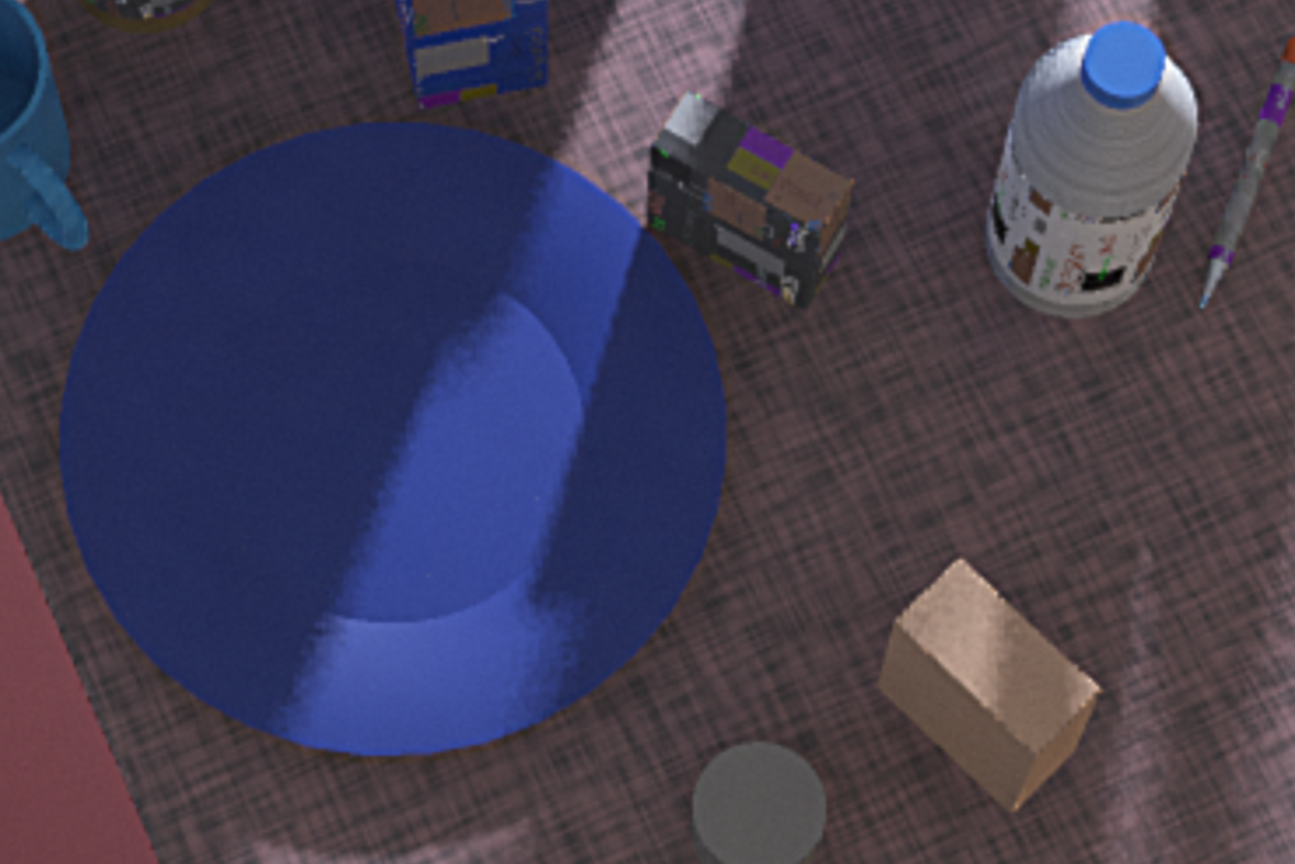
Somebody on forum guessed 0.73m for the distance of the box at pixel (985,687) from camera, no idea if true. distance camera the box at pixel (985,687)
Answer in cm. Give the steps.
True span ≈ 7.8 cm
Edge pixels: (907, 610), (1061, 757)
Span in pixels = √((1061 − 907)² + (757 − 610)²) = 213 px
Focal length ≈ 4410 px
Distance from the camera = focal length × true span / span in pixels = 4410 × 7.8 / 213 = 161.5 cm
